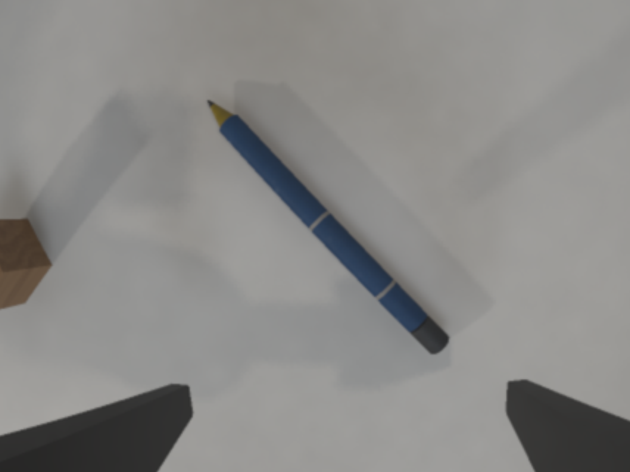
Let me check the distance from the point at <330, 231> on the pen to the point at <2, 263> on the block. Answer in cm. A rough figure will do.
Approx. 15 cm.
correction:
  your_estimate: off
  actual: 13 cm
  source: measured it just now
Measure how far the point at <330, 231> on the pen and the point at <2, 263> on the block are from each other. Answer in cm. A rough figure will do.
13 cm.
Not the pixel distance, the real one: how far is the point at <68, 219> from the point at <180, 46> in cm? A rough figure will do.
Approx. 9 cm.
